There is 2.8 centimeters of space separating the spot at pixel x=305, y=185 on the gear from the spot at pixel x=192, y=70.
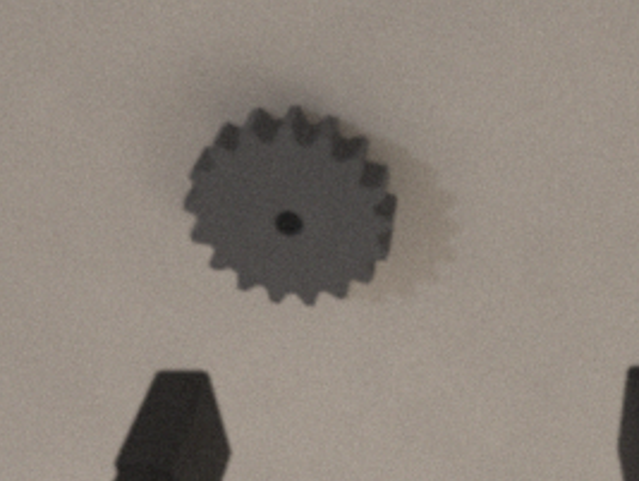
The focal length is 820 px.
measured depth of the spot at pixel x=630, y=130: 14.8 centimeters
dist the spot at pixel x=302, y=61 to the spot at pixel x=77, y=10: 3.8 centimeters
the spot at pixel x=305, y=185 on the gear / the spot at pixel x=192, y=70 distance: 2.8 centimeters
